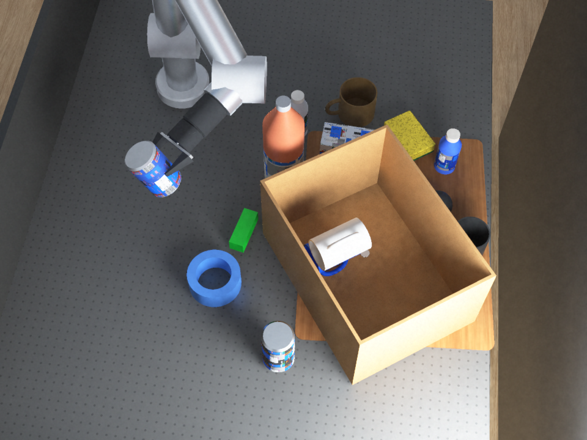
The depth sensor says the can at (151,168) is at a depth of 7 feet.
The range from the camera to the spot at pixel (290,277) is 8 feet.
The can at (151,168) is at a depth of 7 feet.
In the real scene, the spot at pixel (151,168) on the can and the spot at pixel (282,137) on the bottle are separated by 1 foot, point to point.
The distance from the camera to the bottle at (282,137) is 7 feet.
